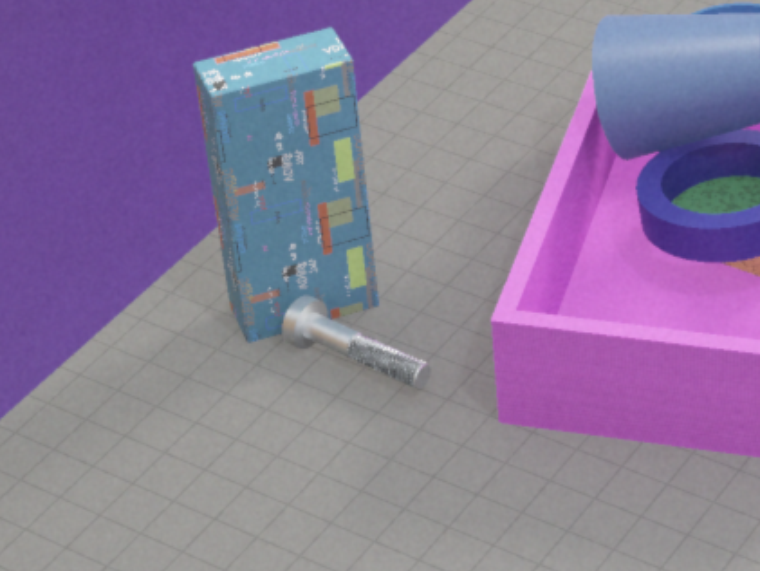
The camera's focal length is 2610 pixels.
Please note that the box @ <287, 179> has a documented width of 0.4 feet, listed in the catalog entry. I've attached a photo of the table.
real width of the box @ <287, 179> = 0.4 feet.
